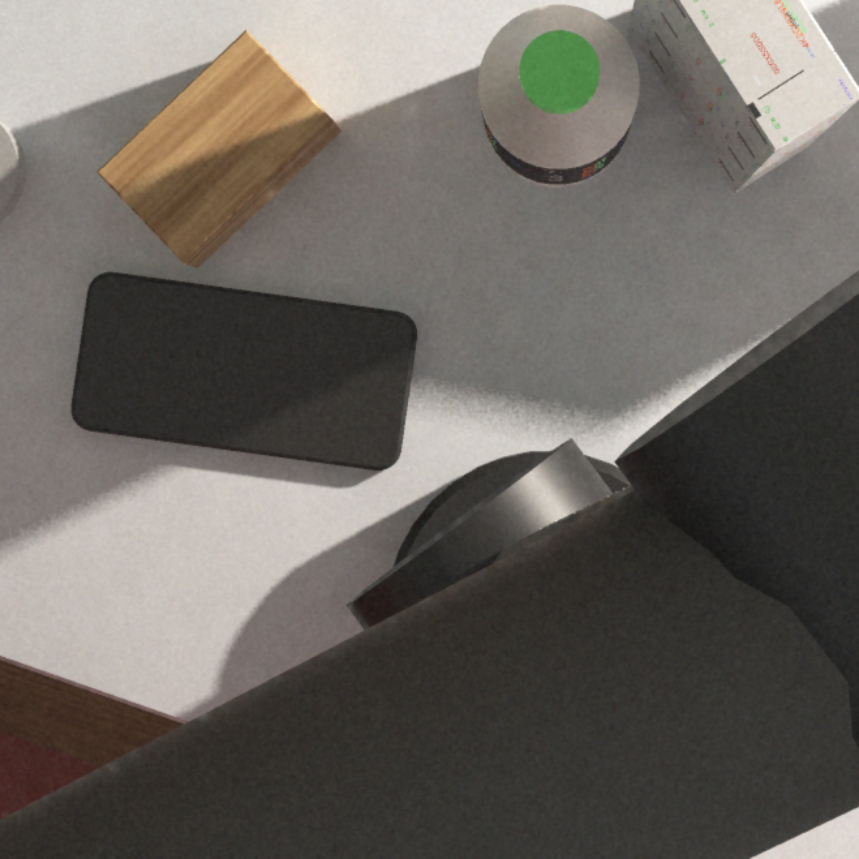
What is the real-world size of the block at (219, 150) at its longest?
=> 85 millimetres
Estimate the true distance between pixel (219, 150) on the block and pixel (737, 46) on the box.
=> 251 millimetres
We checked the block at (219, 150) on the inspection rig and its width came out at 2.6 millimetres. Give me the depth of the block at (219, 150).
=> 1069 millimetres
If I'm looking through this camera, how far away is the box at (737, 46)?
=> 922 millimetres
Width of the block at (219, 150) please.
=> 2.6 millimetres can't be right. It looks like about 57 millimetres.
